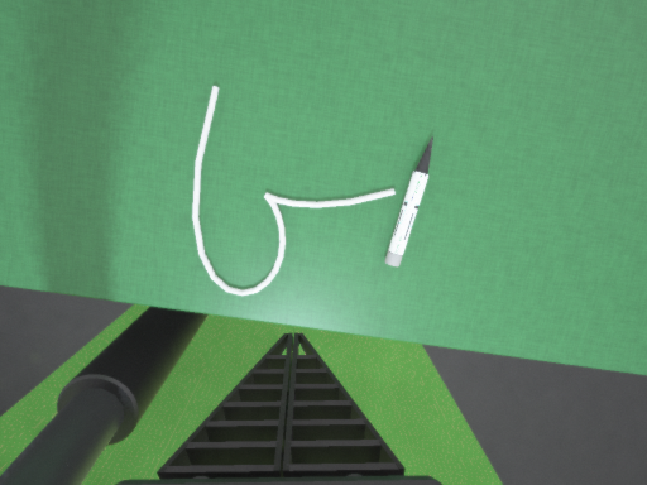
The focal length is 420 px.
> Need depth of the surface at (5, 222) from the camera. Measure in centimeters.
43.8 cm.
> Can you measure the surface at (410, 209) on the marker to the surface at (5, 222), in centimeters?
42.4 cm.
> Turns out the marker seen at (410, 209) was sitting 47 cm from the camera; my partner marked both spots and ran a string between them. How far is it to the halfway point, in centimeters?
23.5 cm.
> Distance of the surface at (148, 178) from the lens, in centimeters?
47.3 cm.
